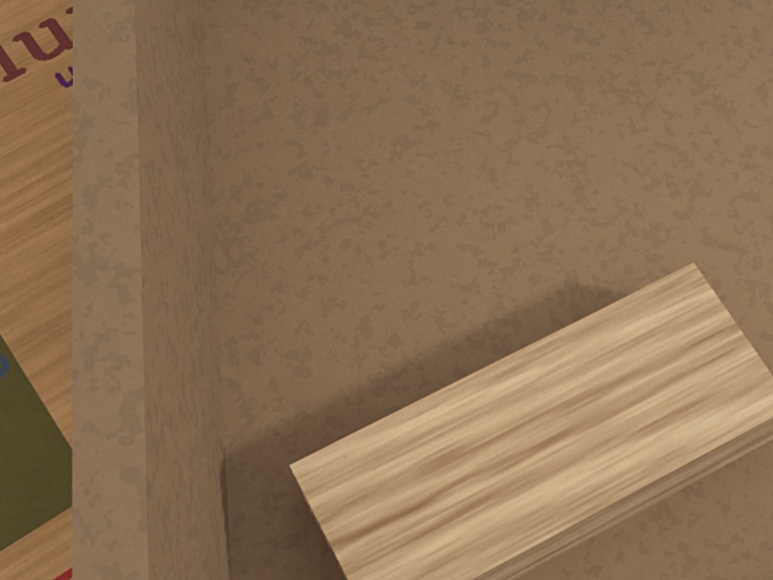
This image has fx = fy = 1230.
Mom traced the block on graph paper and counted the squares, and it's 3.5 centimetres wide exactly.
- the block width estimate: 3.5 centimetres
